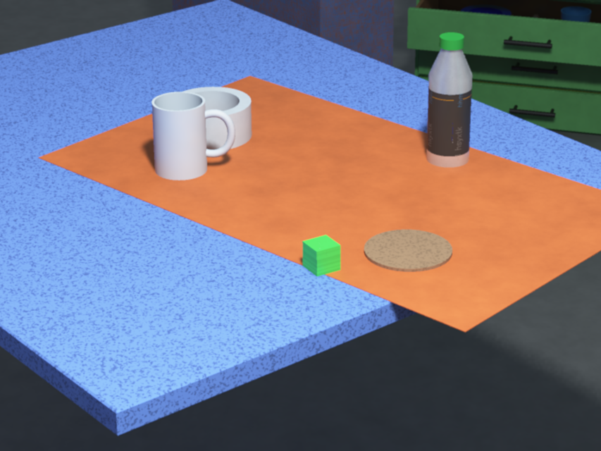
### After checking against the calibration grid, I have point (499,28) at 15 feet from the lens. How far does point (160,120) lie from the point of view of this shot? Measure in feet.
8

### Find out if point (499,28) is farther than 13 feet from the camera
Yes

